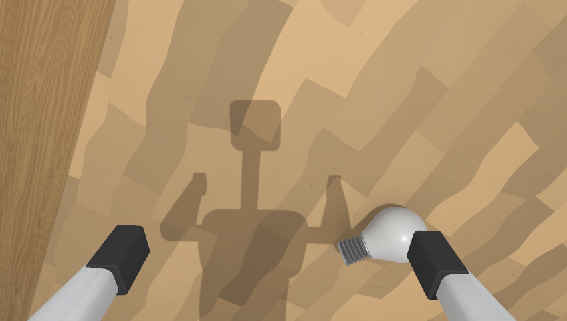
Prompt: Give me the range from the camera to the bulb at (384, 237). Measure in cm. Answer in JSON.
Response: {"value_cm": 25.3}

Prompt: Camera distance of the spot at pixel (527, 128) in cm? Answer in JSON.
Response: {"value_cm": 25.2}

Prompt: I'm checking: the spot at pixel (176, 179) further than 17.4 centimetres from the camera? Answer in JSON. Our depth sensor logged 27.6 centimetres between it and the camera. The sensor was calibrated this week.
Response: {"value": true}

